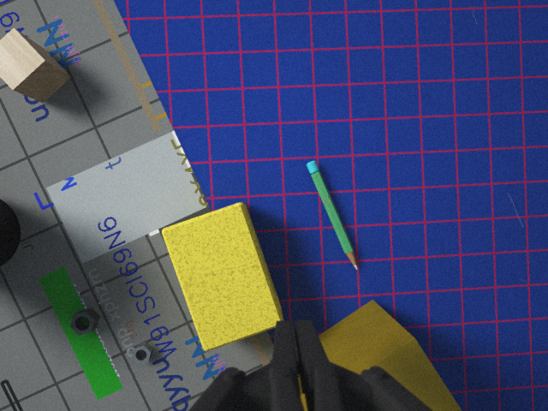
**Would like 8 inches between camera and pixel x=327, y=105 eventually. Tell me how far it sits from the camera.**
Approx. 9.7 inches.

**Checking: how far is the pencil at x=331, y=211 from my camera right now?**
Approx. 9.5 inches.

